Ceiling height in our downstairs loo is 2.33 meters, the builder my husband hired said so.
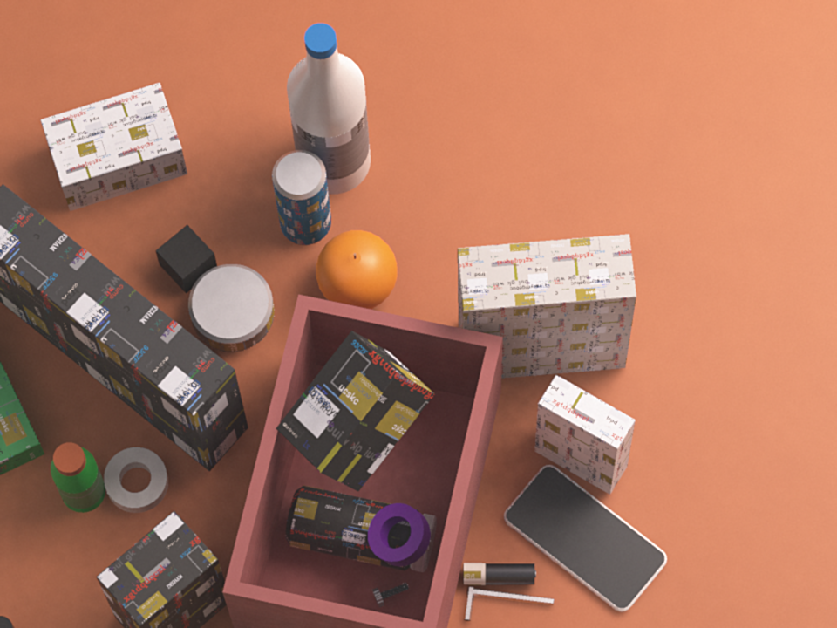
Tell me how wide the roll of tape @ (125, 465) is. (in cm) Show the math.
Distance ~ 296.9 cm
Edge pixels: (107, 490), (164, 469)
Apparent size = sqrt((164 - 107)**2 + (490 - 469)**2) = 61 px
Focal length ~ 3000 px
True size = distance * apparent size / focal length = 296.9 * 61 / 3000 = 6.0 cm
